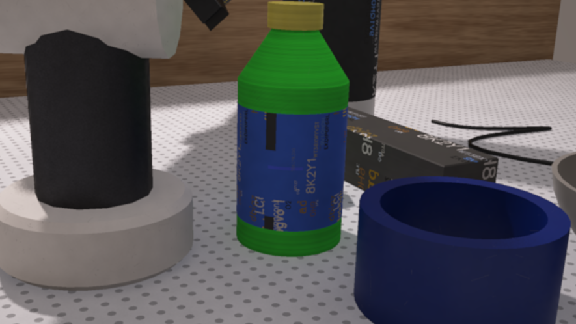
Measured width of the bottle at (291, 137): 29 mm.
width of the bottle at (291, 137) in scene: 29 mm
